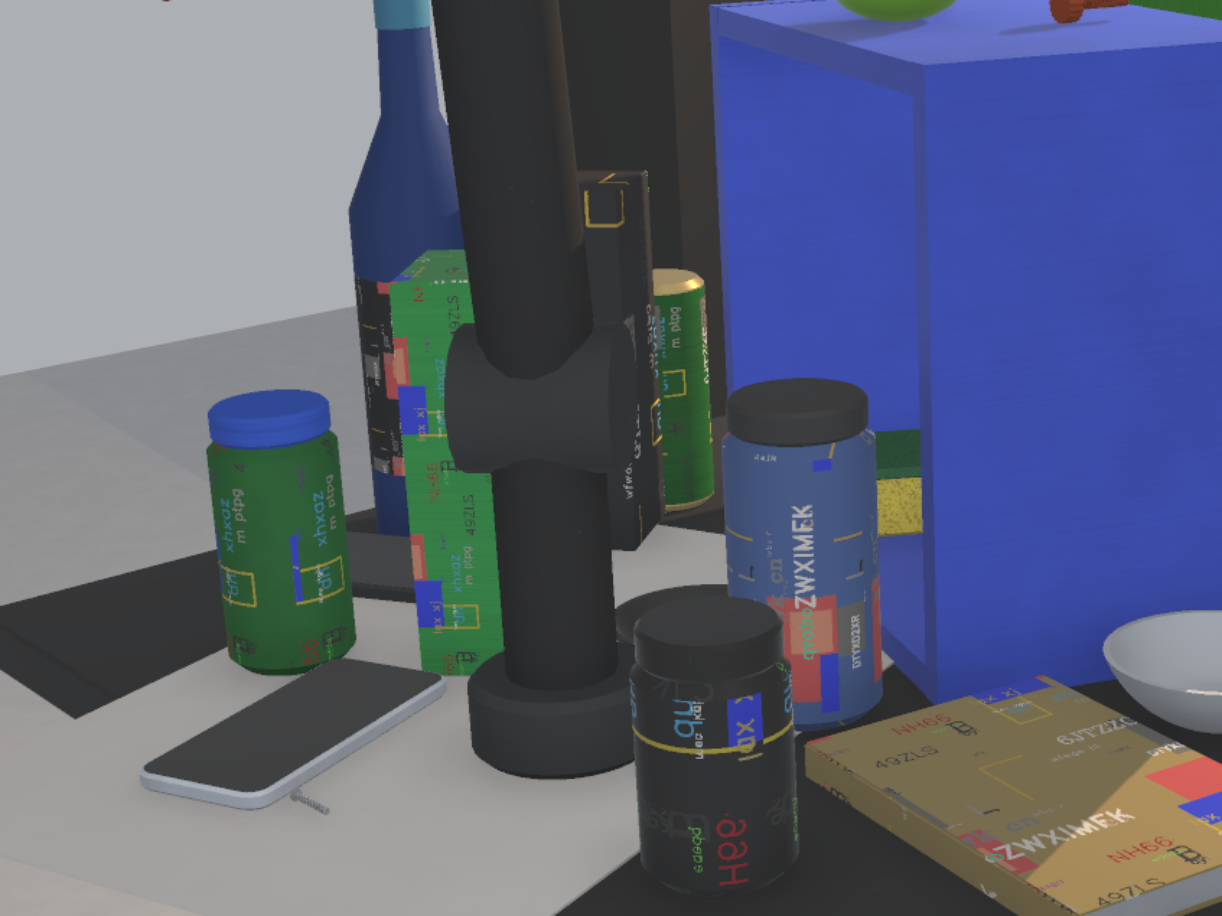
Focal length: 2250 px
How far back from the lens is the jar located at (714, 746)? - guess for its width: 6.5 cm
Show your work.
Real size ≈ 5.9 cm
Endpoints: (634, 750), (793, 742)
Size in pixels = sqrt((793 - 634)^2 + (750 - 742)^2) = 159 px
Distance from the camera = focal length * real size / size in pixels = 2250 * 5.9 / 159 = 83.5 cm
